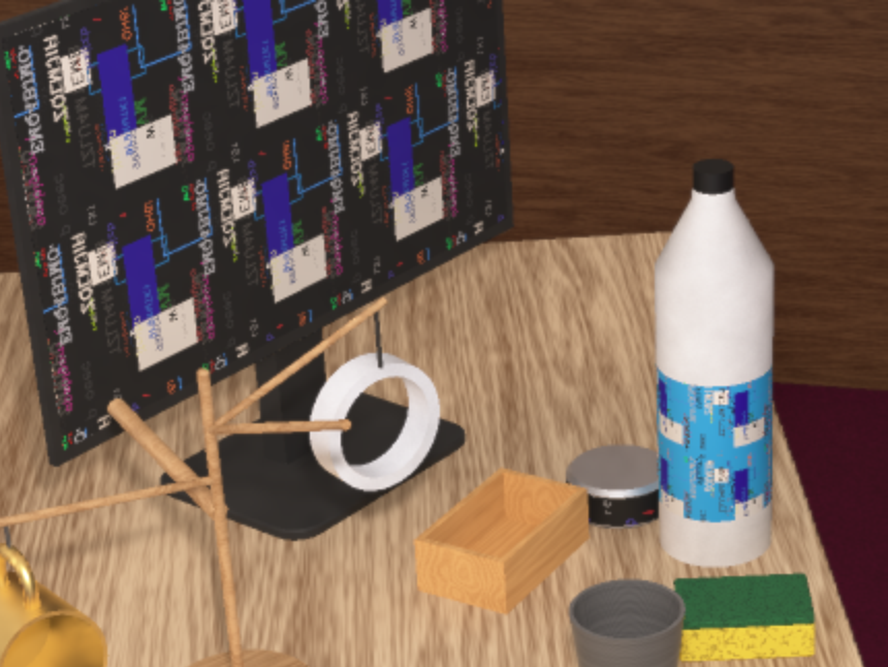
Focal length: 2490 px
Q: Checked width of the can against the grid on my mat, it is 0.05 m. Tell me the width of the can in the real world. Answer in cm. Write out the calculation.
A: True size = 5.0 cm (given)
So the width is 5.0 cm.
